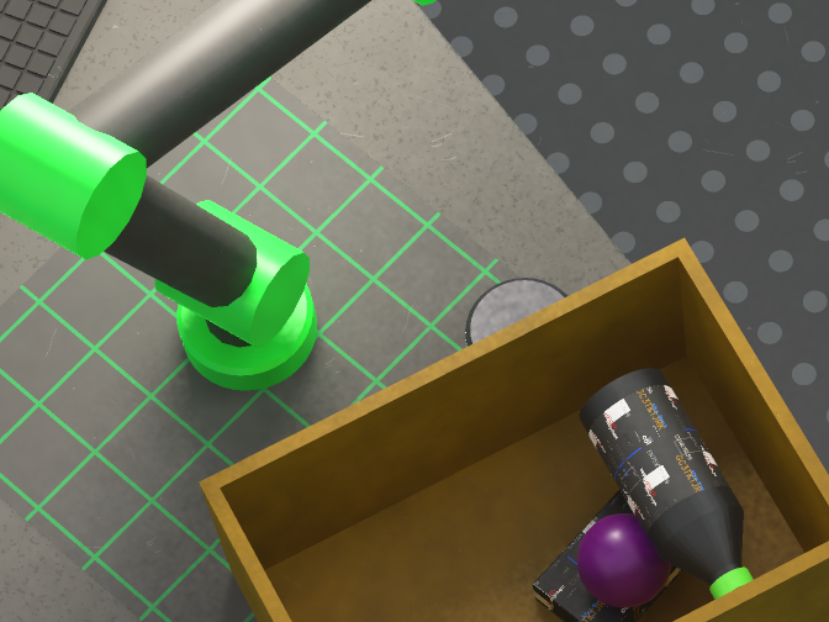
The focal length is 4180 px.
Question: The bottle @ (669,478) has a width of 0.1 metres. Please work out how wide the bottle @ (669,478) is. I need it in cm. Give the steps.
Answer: True size = 10.0 cm (from the question)
There's nothing to calculate: the width is 10.0 cm.
